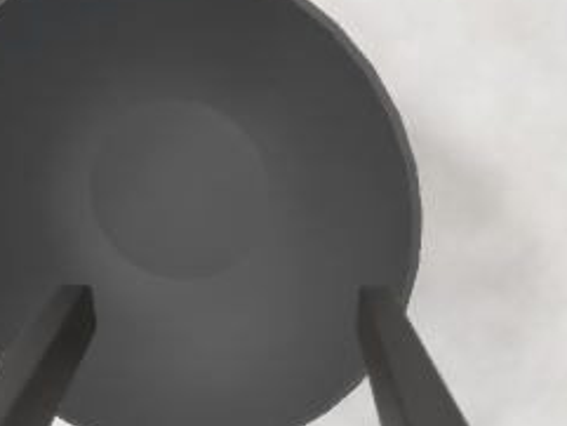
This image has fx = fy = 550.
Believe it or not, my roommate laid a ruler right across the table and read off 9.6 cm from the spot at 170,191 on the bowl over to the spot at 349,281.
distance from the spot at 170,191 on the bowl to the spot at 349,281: 9.6 cm
